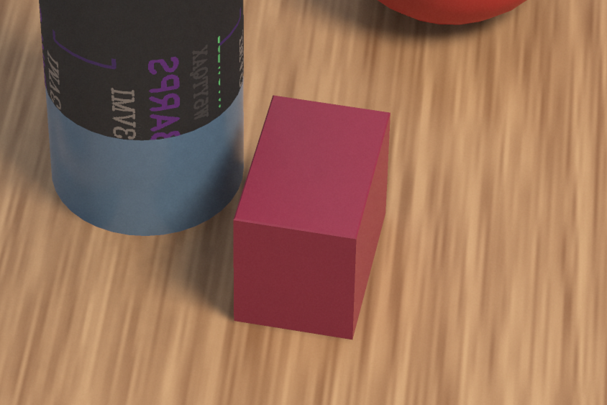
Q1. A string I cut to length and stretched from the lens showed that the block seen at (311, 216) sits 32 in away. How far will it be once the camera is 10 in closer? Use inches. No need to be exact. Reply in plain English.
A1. That would be 22 in.

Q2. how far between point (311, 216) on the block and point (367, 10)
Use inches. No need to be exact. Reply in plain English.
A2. A string stretched from point (311, 216) on the block to point (367, 10) would measure 6 in.

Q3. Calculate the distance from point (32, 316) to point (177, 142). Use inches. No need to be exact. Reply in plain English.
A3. In the real scene, point (32, 316) and point (177, 142) are separated by 3 in, point to point.

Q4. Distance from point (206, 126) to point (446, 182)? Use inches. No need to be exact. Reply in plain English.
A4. From point (446, 182) to point (206, 126) it is 4 in.

